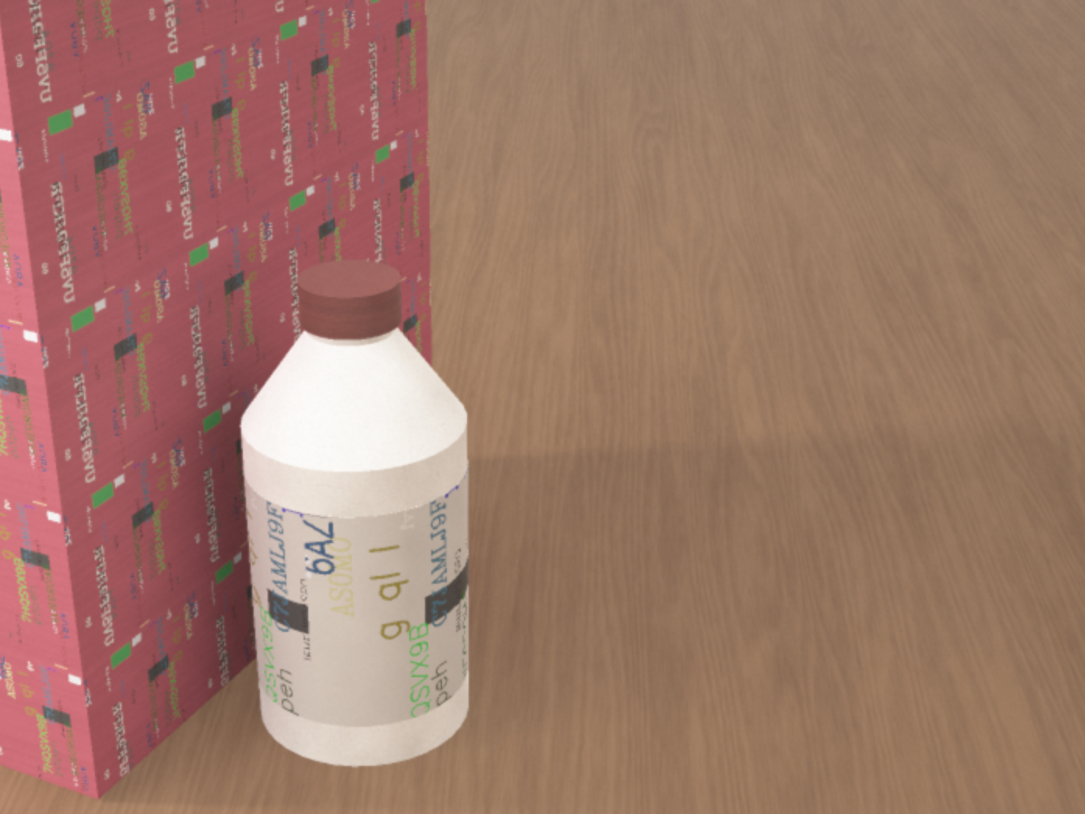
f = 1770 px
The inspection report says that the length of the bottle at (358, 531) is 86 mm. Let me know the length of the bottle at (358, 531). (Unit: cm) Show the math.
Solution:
Physical span = 8.6 cm (given)
Answer: 8.6 cm
